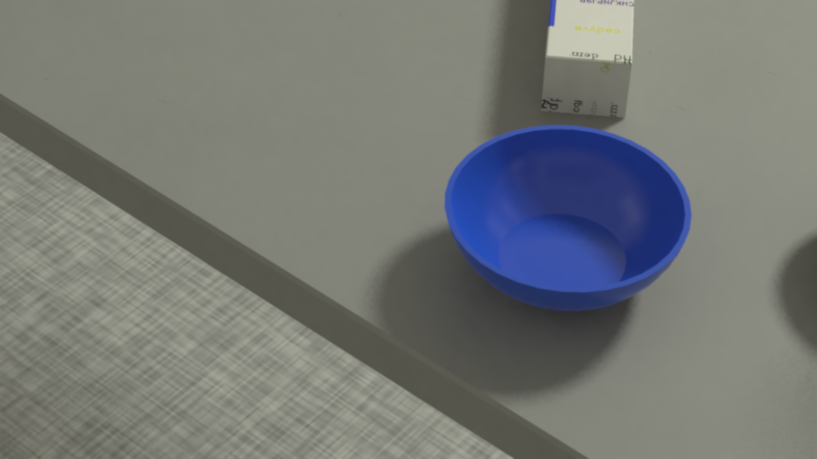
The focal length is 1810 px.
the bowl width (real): 11.4 cm
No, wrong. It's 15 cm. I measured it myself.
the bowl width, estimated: 15 cm
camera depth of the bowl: 117.8 cm
